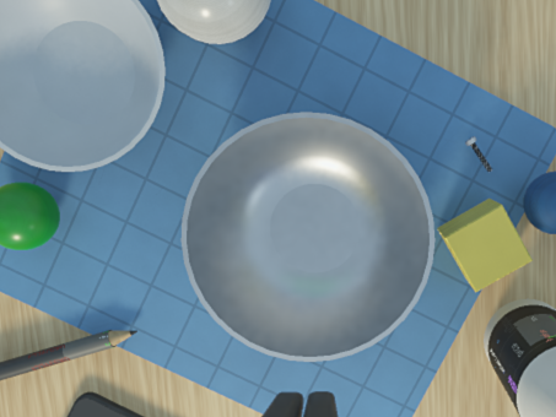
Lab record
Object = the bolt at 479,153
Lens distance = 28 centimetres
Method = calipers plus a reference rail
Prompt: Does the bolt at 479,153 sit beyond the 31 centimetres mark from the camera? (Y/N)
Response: N

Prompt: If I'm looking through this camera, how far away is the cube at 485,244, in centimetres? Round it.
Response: Depth: 26 centimetres.

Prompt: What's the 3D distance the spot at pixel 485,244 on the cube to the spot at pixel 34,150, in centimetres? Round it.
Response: It comes to 21 centimetres.

